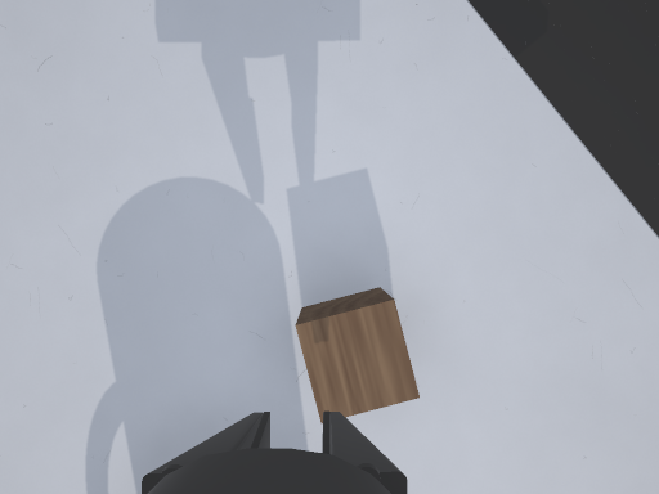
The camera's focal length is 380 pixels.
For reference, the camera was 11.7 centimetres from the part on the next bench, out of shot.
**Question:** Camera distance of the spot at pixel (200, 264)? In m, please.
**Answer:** Measured from the camera, the spot at pixel (200, 264) is 0.18 m away.

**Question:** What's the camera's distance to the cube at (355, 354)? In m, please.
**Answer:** The z-distance from the camera to the cube at (355, 354) is 0.142 m.

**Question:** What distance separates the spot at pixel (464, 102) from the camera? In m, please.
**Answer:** The camera sees the spot at pixel (464, 102) at a depth of 0.179 m.

